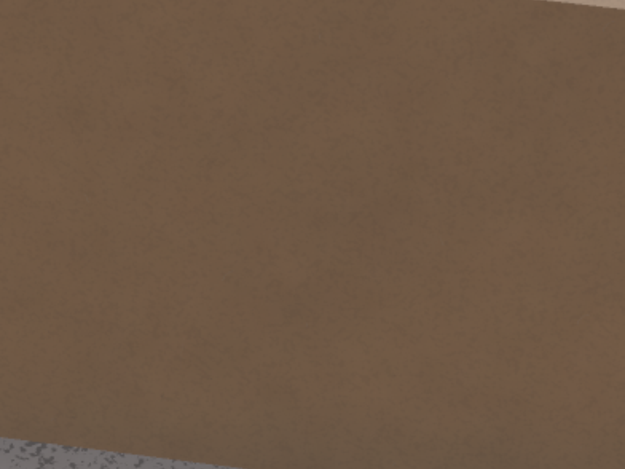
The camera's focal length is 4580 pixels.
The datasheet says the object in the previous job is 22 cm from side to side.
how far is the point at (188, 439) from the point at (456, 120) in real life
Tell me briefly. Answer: The distance is about 13.9 cm.
